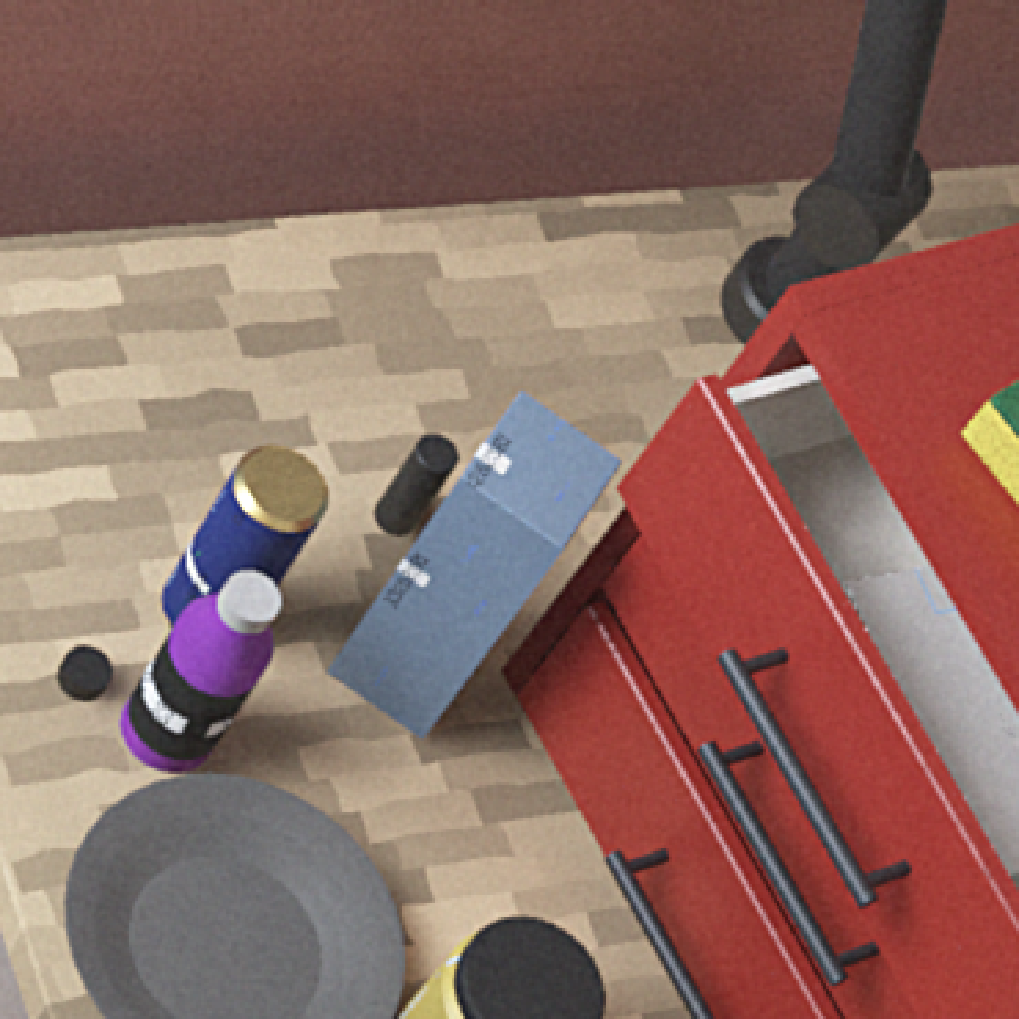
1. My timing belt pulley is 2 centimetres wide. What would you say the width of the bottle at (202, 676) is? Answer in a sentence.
The width of the bottle at (202, 676) is 5 centimetres.
